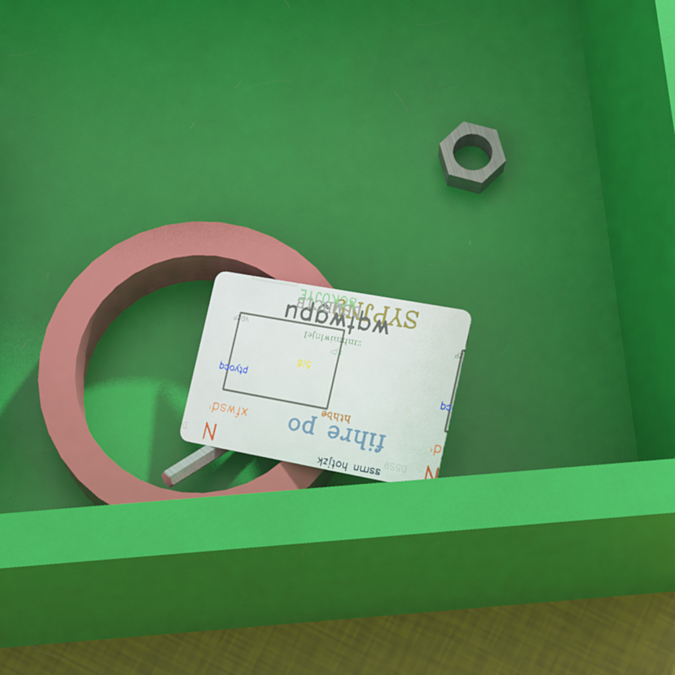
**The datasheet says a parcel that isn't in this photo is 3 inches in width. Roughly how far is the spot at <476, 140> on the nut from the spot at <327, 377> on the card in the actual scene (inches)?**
4.1 inches

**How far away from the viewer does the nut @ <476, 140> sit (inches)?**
26.1 inches

